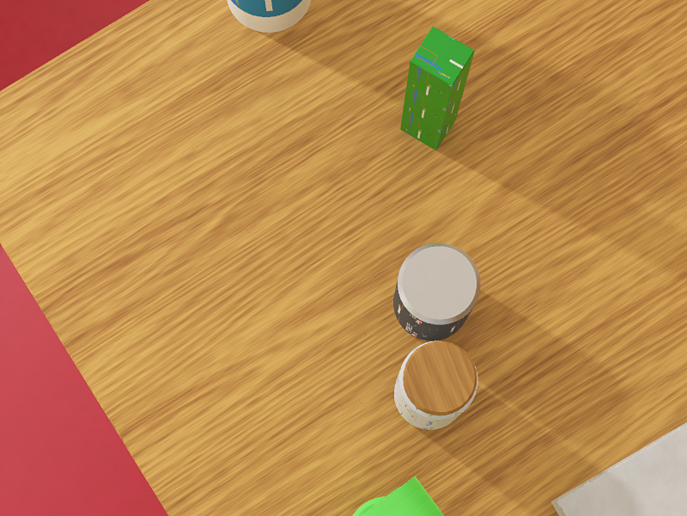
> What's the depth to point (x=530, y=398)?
Approximately 122.2 cm.
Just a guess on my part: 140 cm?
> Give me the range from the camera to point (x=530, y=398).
Approximately 122.2 cm.
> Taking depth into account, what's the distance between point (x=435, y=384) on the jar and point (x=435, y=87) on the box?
Approximately 25.7 cm.
